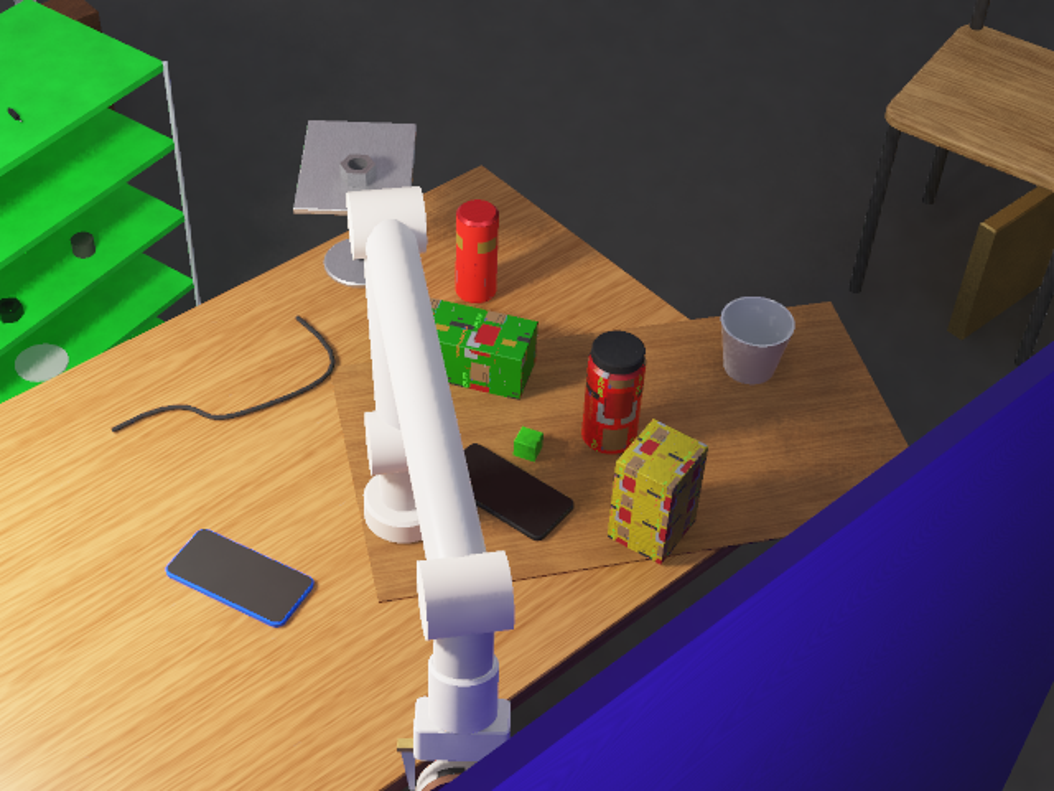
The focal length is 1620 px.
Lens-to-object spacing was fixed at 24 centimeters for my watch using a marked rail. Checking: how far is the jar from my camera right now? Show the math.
Actual span ≈ 6.4 cm
Opposite edges: (585, 389), (640, 395)
Apparent span = √((640 − 585)² + (395 − 389)²) = 55 px
Distance = focal length × actual span / apparent span = 1620 × 6.4 / 55 = 188.5 cm
